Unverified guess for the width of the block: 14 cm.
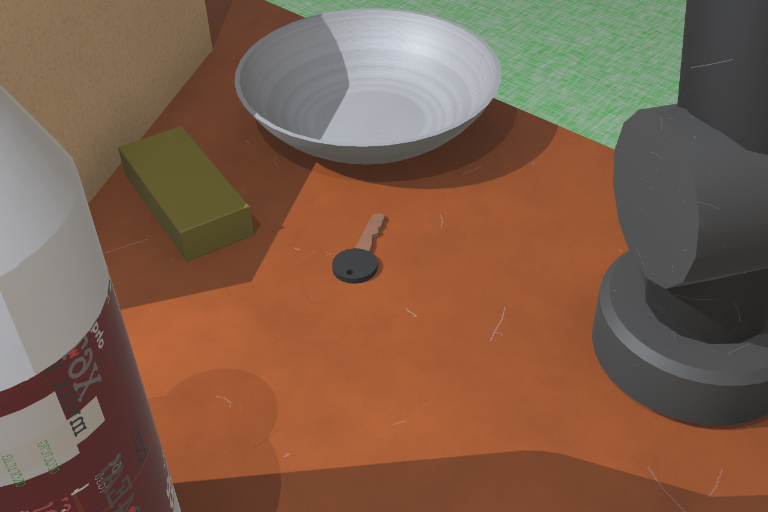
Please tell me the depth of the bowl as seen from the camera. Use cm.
62.5 cm.
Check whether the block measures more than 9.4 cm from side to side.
No.
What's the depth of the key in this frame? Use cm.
49.5 cm.
